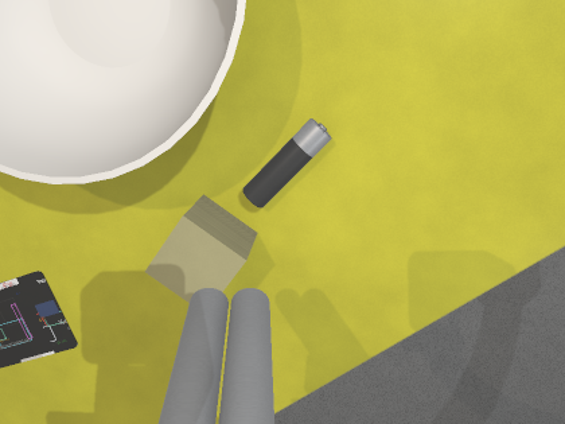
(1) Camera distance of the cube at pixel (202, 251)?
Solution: Its depth is about 195 mm.
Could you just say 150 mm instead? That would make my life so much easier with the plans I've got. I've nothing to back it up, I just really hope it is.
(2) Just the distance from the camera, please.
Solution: Estimated at 195 mm.
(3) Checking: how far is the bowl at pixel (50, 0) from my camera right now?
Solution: The depth is 195 mm.
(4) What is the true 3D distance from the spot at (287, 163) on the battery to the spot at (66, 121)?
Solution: 109 mm
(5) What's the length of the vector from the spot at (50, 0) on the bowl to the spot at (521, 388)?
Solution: Approximately 1472 mm.
